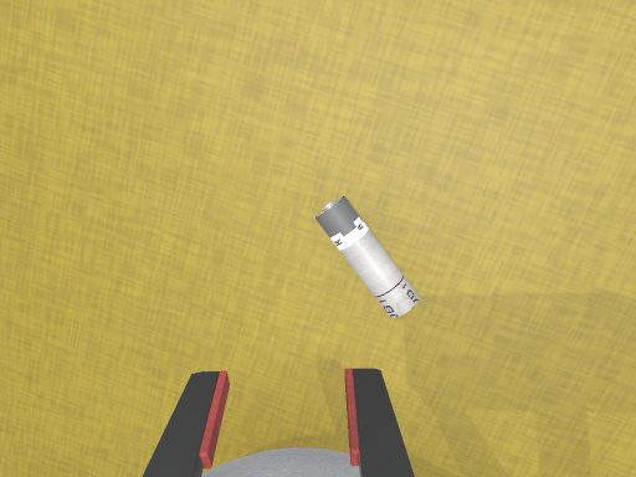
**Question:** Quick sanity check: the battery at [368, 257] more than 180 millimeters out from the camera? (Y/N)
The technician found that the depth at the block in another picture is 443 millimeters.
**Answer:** N

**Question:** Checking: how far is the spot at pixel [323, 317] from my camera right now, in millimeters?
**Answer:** 174

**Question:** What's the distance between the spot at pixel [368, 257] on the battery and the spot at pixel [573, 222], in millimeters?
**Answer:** 79

